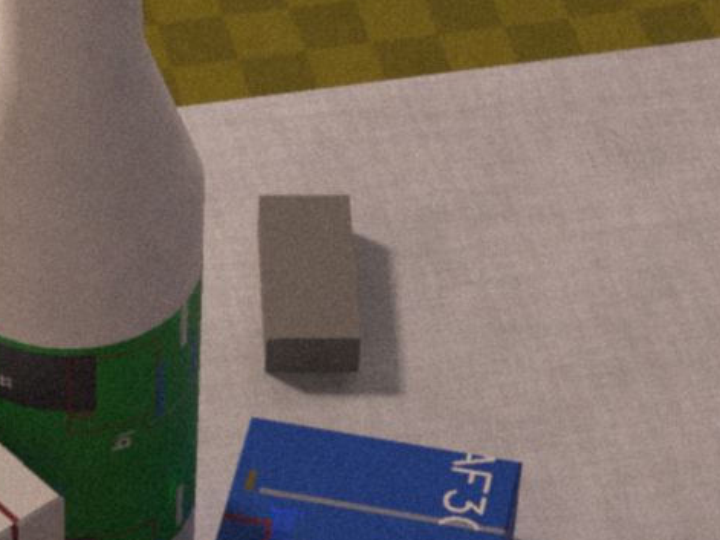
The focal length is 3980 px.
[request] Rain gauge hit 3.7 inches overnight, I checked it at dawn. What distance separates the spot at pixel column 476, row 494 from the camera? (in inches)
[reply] around 38.2 inches
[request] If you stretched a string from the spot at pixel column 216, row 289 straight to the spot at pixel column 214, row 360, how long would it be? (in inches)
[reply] around 1 inch
